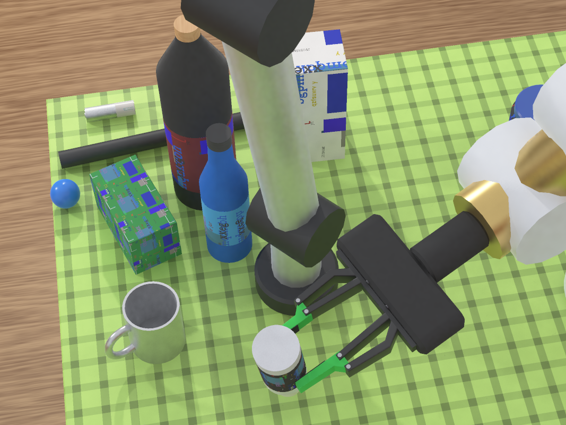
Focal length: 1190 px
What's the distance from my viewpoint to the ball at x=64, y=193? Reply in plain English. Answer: It's 1.58m away.
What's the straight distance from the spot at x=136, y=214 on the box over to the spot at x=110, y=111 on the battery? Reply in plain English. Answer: About 0.23m.
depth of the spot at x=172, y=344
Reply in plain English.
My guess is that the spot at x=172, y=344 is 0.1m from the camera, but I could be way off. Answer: I'd say 1.45m.
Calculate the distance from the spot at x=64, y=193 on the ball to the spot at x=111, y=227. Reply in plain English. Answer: It's about 0.08m.
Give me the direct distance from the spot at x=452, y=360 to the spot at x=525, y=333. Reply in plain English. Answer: About 0.1m apart.
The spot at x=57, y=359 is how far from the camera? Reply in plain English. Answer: 2.33m or so.
